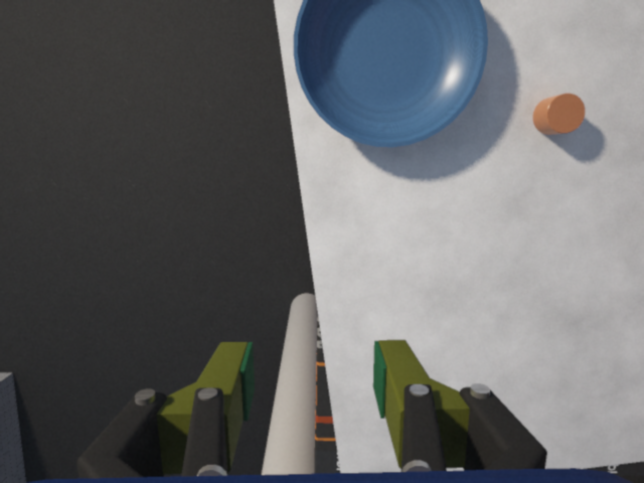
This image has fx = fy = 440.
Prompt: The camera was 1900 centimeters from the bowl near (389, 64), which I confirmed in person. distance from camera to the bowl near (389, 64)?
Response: Roughly 32.4 centimeters. The 1900 centimeters figure must have the wrong number or unit.

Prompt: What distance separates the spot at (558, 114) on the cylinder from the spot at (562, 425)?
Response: around 26.7 centimeters

